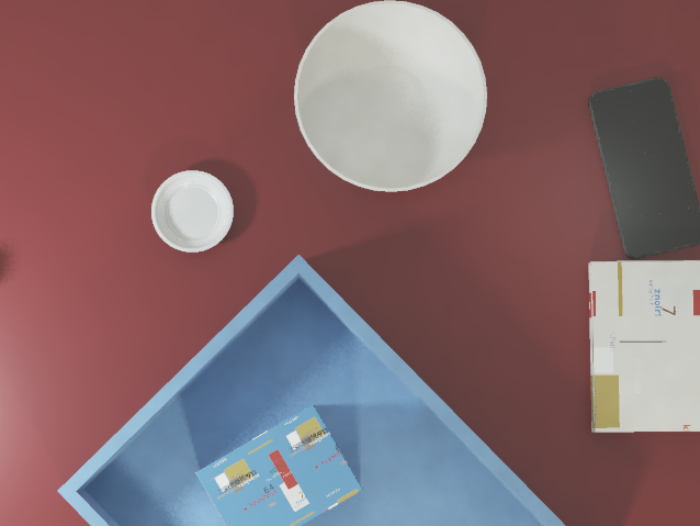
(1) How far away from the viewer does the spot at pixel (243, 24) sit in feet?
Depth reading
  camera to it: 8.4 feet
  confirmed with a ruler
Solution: 8.4 feet
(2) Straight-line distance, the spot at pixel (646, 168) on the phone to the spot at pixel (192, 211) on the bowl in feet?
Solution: approx. 1.7 feet
